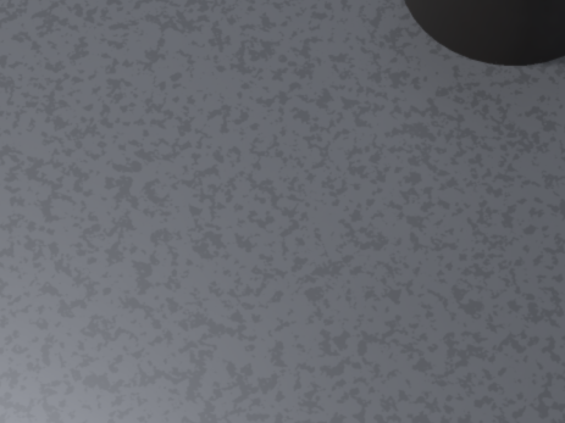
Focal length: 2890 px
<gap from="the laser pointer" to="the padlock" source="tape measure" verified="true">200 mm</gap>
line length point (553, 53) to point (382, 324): 123 mm
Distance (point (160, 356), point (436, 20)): 158 mm
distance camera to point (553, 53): 997 mm
